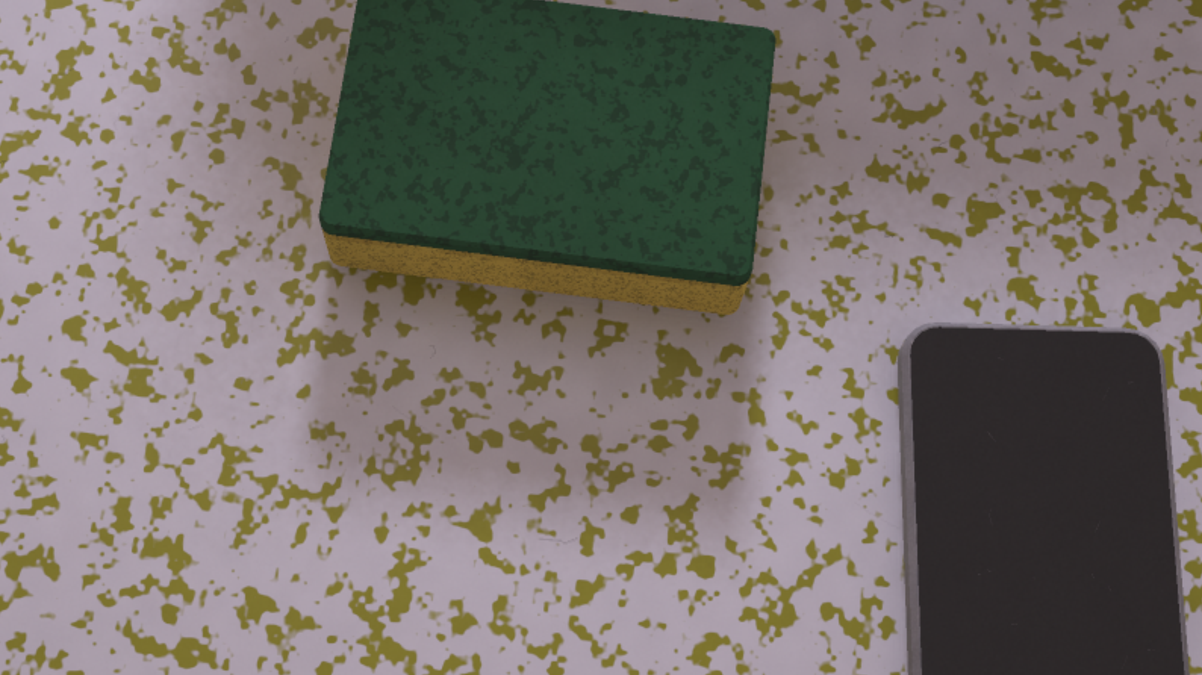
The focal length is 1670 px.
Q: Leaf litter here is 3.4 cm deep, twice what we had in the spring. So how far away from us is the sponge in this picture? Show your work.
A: Physical span: about 7.8 cm
Opposite edges: (529, 290), (565, 3)
Span in pixels = sqrt((565 - 529)^2 + (290 - 3)^2) = 289 px
Distance = focal length * physical span / span in pixels = 1670 * 7.8 / 289 = 45.1 cm
